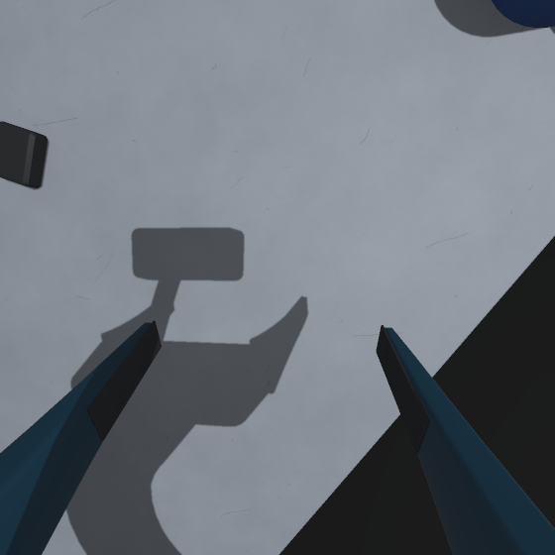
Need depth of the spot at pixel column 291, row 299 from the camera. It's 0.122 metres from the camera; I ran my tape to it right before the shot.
The camera is 0.122 metres from the spot at pixel column 291, row 299.
